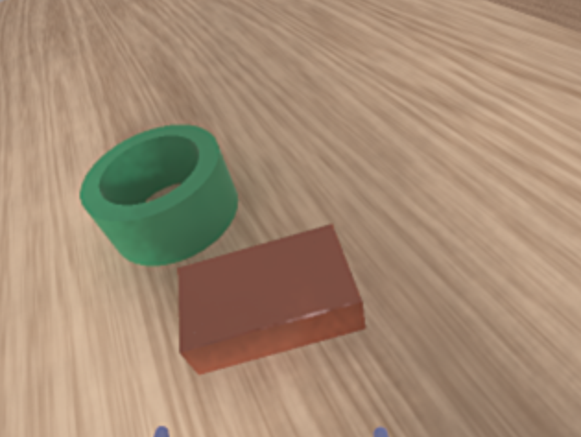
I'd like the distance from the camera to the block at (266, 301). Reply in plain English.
Depth: 225 mm.

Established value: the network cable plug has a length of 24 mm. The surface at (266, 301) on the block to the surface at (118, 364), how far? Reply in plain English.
Looks like 105 mm.

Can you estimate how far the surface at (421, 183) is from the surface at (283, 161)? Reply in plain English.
About 114 mm, straight-line.

